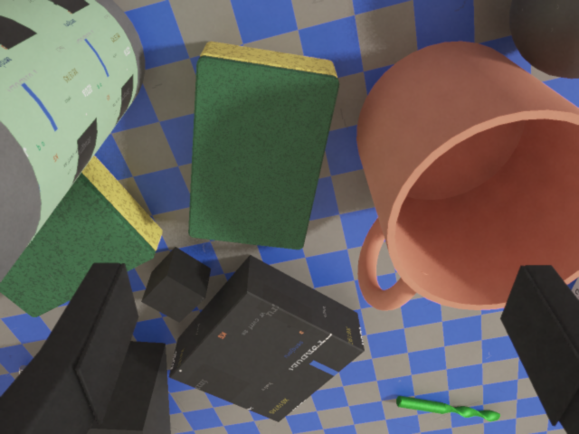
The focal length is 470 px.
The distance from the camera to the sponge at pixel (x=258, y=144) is 22.3 cm.
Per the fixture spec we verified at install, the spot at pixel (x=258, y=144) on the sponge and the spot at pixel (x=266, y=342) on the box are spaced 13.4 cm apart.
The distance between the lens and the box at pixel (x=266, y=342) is 29.5 cm.
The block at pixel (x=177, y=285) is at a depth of 27.8 cm.
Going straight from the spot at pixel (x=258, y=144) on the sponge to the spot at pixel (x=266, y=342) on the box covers 13.4 cm.
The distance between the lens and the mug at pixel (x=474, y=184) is 26.9 cm.
